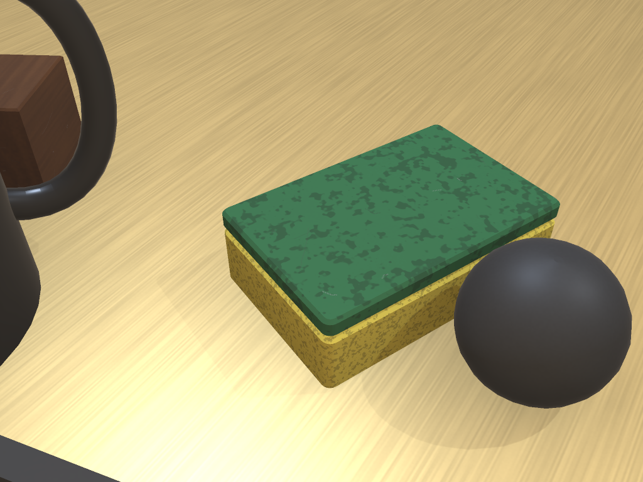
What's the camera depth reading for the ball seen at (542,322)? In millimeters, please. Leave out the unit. 150
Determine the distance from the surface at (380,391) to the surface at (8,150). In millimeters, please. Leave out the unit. 149
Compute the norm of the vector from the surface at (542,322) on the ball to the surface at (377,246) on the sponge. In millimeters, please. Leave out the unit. 50
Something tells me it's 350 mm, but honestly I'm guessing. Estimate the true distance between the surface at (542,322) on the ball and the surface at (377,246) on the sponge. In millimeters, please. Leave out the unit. 50
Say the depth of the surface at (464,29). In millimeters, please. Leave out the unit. 357
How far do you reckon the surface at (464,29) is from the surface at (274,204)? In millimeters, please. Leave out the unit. 211
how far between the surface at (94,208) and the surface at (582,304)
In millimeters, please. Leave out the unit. 170
